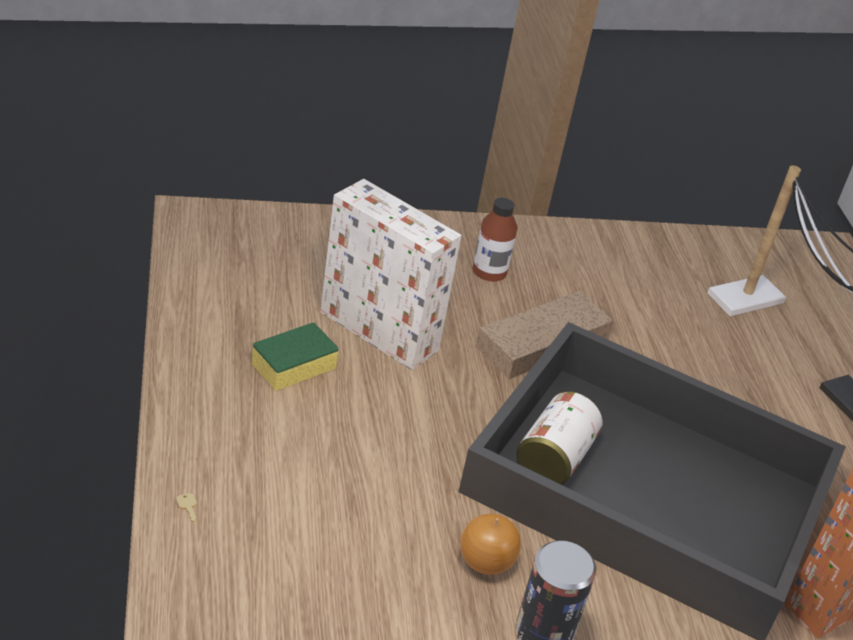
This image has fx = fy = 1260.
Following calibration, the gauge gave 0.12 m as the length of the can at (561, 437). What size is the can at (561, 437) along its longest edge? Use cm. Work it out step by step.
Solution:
True size ≈ 12.0 cm (from the question)
No estimate is needed, so the answer is 12.0 cm.
